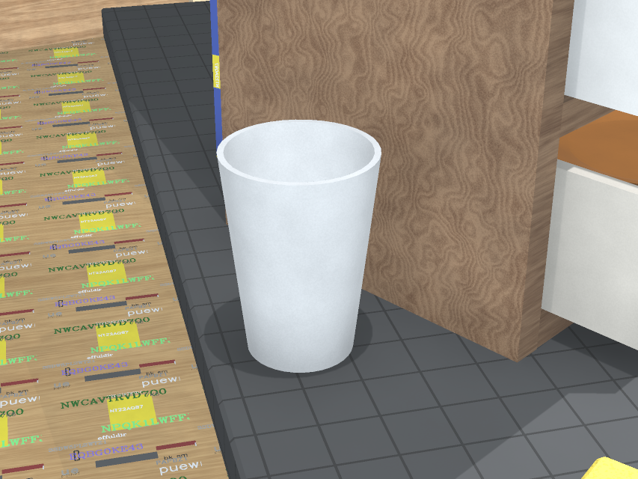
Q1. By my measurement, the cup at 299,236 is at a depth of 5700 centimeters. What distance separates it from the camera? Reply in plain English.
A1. 5700 centimeters can't be right. It looks like about 49.2 centimeters.

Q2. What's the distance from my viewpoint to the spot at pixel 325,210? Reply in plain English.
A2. About 48.7 centimeters.

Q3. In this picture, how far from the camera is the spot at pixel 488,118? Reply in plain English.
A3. Depth: 50.5 centimeters.

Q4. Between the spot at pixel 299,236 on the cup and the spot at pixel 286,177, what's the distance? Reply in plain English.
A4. I get 6.4 centimeters.

